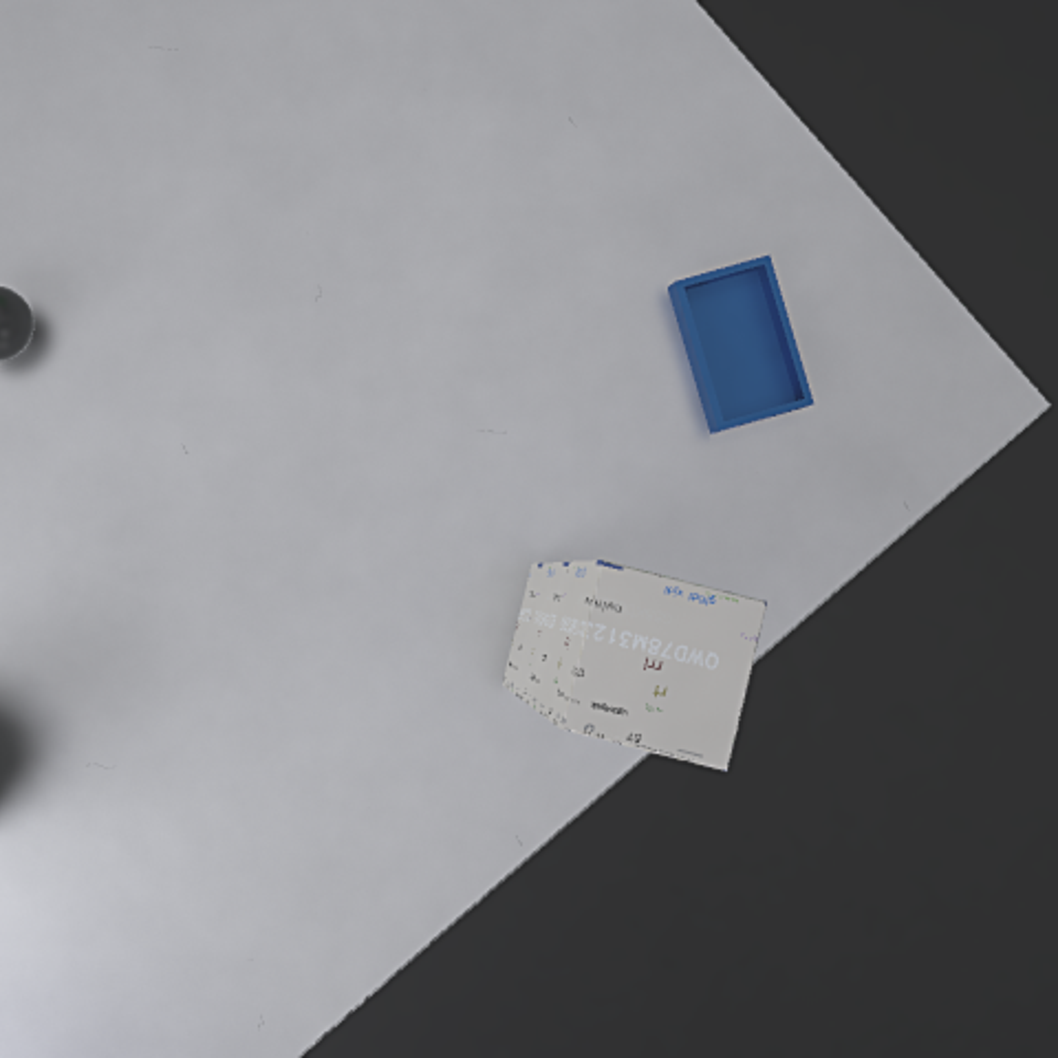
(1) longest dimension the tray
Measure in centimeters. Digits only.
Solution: 9
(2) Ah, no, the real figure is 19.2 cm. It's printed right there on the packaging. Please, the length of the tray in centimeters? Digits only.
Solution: 19.2
